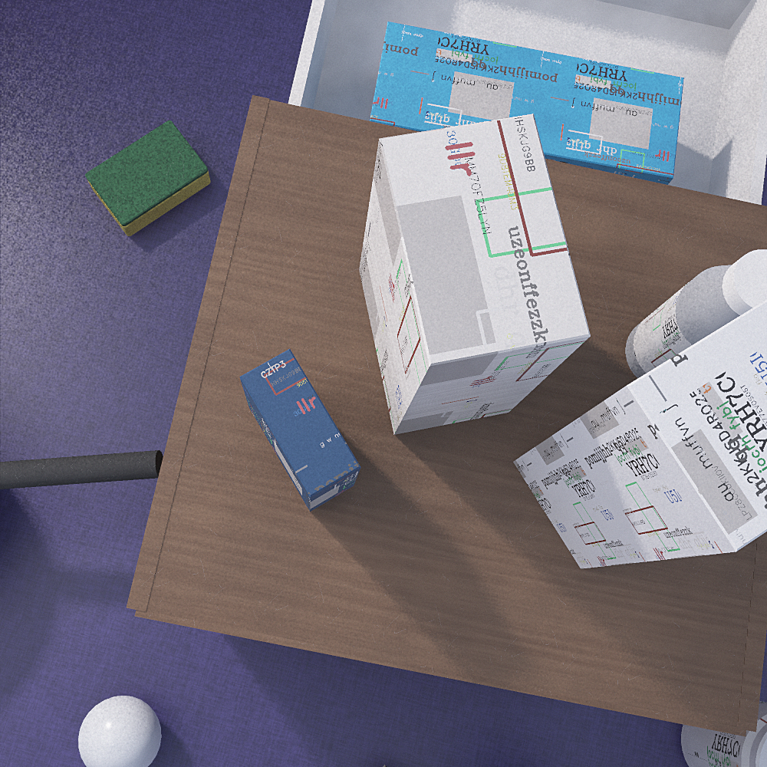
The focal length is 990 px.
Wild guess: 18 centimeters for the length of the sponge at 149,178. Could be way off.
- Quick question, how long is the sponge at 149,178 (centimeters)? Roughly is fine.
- 10 centimeters.
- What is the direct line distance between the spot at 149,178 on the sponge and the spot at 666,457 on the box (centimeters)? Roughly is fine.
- 69 centimeters.
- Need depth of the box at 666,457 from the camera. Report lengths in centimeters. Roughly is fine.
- 37 centimeters.
